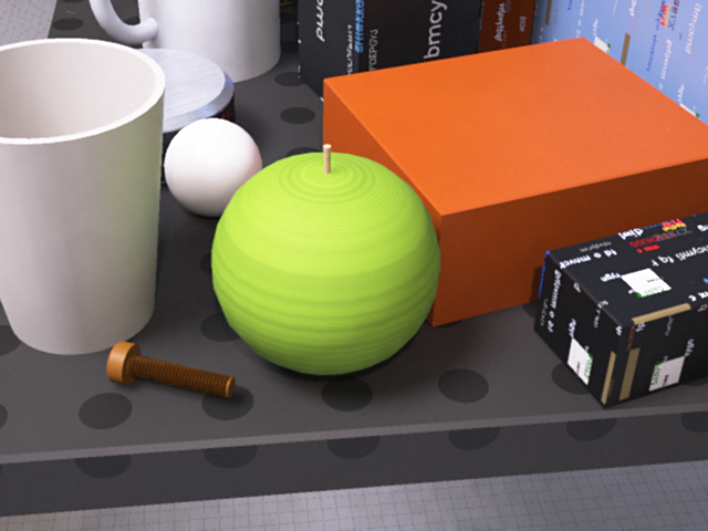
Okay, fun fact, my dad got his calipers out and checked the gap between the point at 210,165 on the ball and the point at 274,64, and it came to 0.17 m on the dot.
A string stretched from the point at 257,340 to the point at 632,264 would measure 0.136 m.
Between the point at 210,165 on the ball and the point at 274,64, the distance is 0.17 m.
